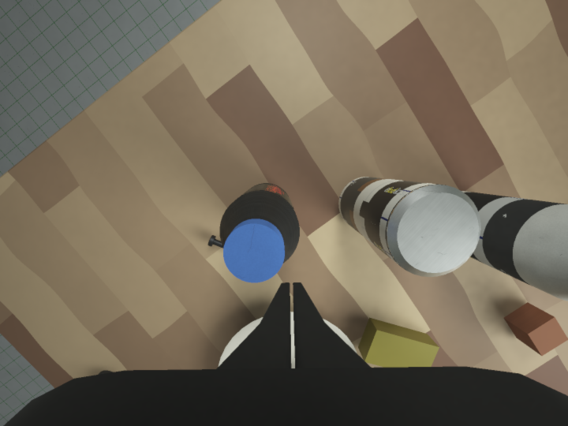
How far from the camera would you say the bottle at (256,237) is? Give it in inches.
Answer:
5.3
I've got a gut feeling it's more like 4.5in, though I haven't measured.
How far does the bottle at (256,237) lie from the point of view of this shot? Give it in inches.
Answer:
5.3
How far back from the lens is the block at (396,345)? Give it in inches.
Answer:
11.2
